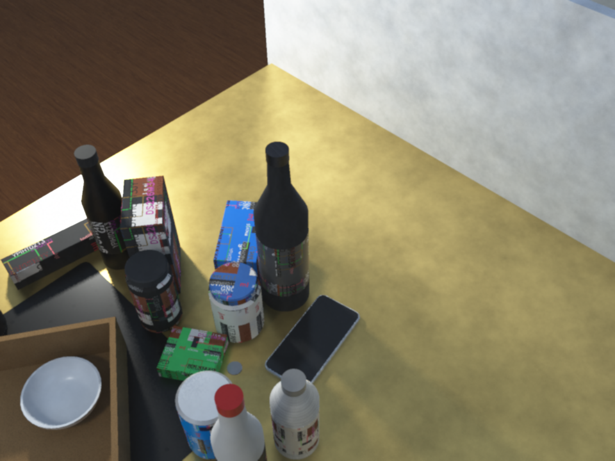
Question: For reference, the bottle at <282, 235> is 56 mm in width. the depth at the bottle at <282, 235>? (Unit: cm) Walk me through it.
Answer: Physical size = 5.6 cm (your figure)
Endpoints: (255, 227), (308, 225)
Size in pixels = sqrt((308 - 255)**2 + (227 - 225)**2) = 53 px
Focal length ~ 670 px
Distance = focal length * physical size / size in pixels = 670 * 5.6 / 53 = 70.8 cm
